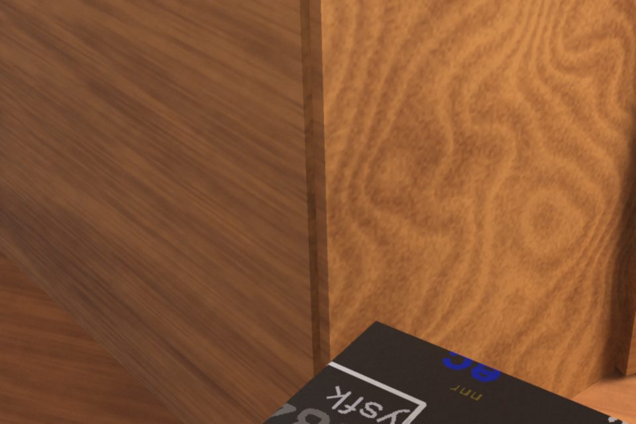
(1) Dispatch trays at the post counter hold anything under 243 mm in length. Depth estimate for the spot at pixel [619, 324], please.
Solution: The range from the camera to the spot at pixel [619, 324] is 526 mm.
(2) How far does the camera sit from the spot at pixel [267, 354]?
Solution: The distance between the lens and the spot at pixel [267, 354] is 427 mm.
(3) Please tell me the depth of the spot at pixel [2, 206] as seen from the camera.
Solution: The range from the camera to the spot at pixel [2, 206] is 614 mm.
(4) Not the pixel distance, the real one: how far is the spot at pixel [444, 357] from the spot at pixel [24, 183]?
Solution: The Euclidean distance from the spot at pixel [444, 357] to the spot at pixel [24, 183] measures 359 mm.
